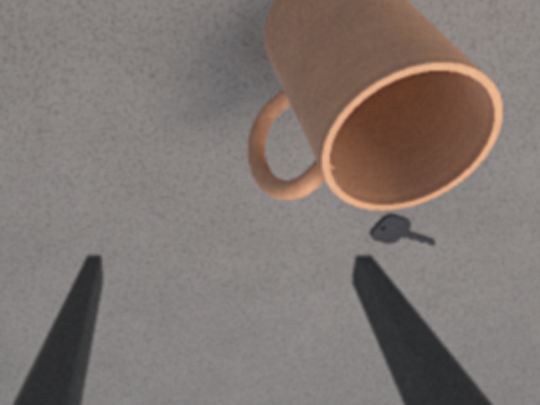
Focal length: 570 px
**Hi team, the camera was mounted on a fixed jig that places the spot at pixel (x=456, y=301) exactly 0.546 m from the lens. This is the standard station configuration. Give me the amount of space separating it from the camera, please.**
0.546 m

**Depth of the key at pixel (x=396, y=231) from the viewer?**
0.456 m

